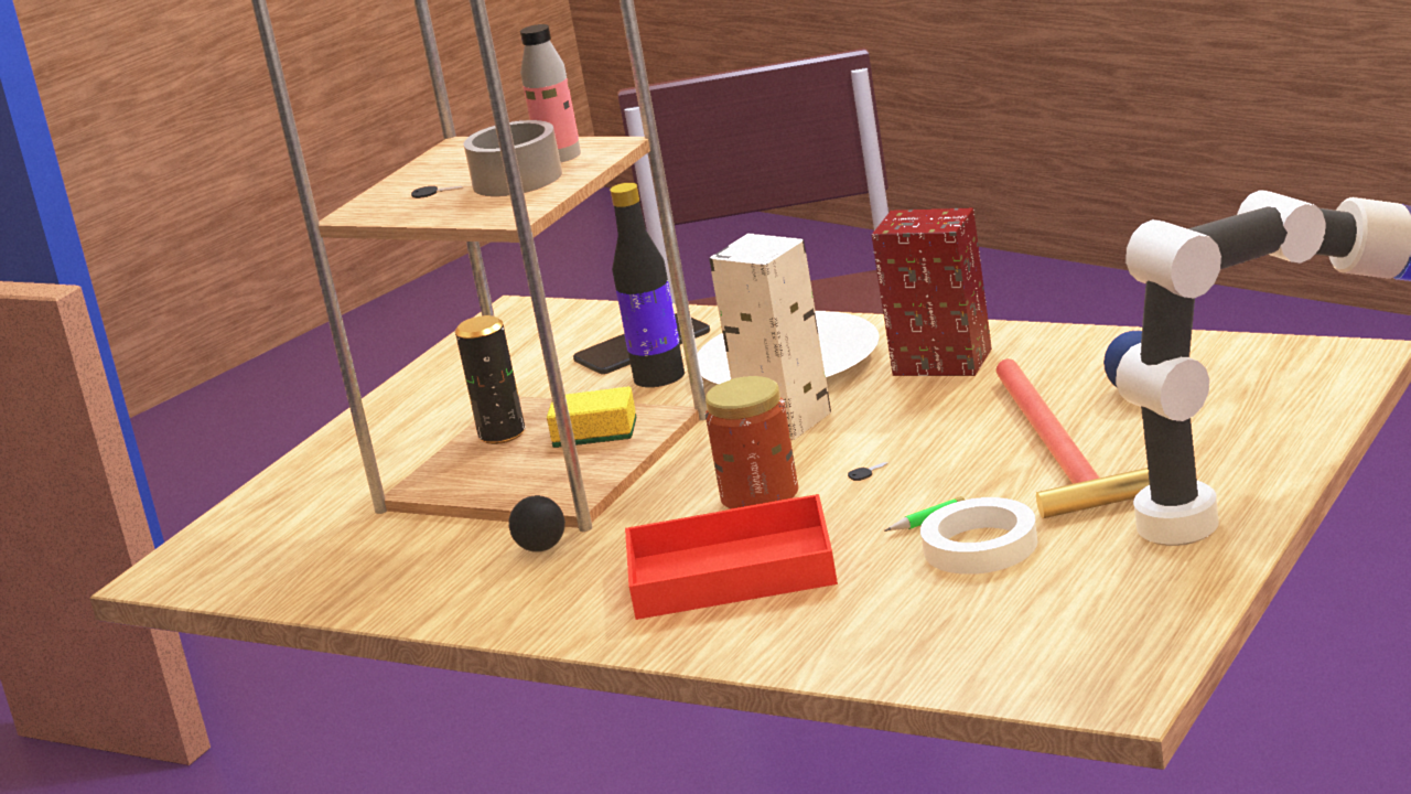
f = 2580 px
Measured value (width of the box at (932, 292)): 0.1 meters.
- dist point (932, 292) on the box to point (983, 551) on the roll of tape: 0.42 meters
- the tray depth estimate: 2.25 meters
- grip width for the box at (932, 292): 0.1 meters
